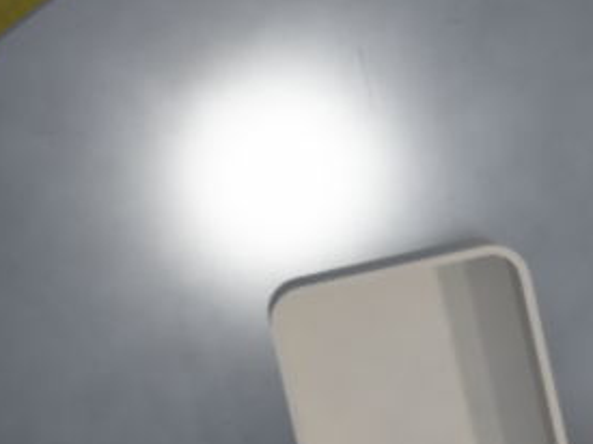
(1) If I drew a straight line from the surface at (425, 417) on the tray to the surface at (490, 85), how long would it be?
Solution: 115 mm
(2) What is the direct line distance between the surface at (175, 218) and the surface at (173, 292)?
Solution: 25 mm
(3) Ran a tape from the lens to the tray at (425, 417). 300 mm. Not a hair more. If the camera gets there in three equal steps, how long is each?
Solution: 100 mm
